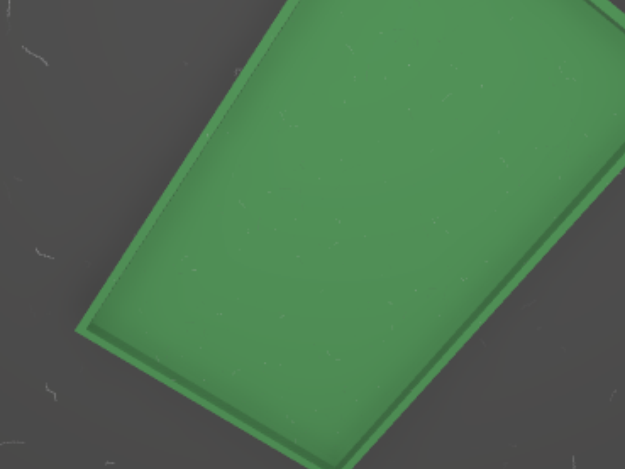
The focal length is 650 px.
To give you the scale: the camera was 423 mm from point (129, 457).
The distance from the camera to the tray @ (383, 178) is 348 mm.
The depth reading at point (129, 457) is 423 mm.
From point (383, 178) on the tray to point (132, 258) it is 149 mm.
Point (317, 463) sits 408 mm from the camera.
